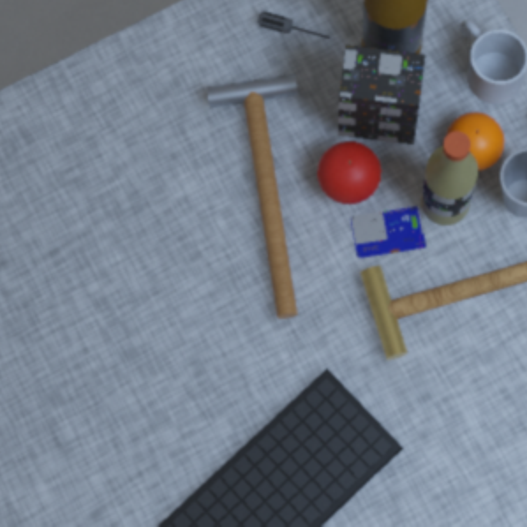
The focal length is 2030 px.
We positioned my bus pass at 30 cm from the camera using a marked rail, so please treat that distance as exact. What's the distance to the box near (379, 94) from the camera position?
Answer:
237 cm.
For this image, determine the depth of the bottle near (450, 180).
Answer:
232 cm.
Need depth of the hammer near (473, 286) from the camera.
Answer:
242 cm.
